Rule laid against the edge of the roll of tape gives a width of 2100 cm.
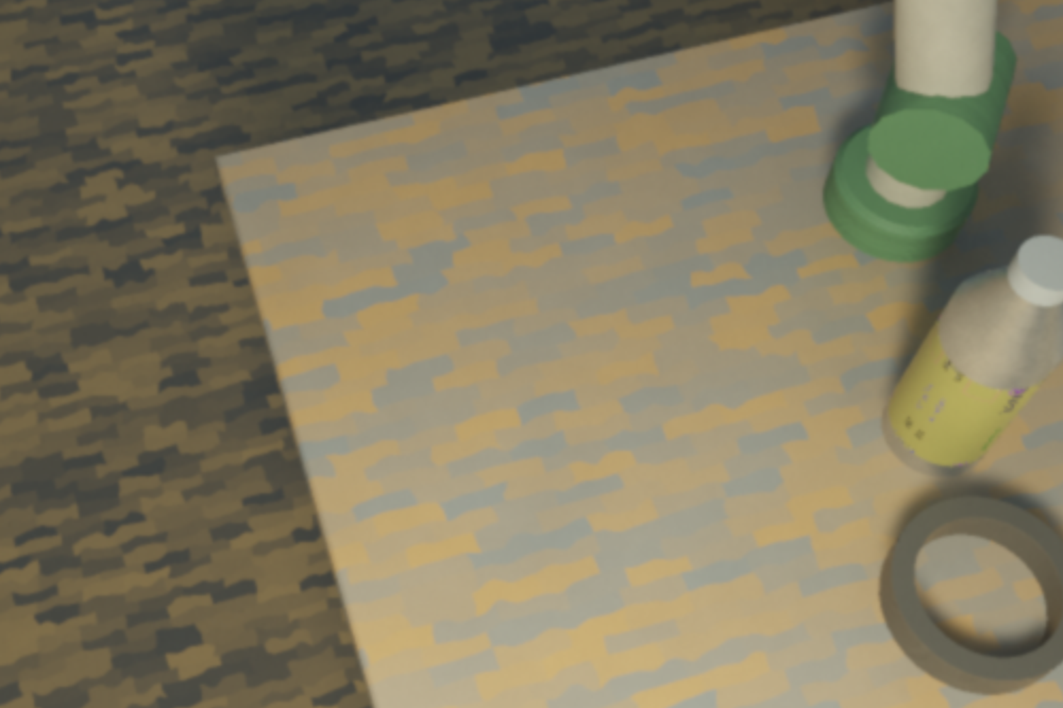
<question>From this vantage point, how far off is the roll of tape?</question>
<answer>77.7 cm</answer>
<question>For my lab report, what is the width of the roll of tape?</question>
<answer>Roughly 9.8 cm. The 2100 cm figure must have the wrong number or unit.</answer>
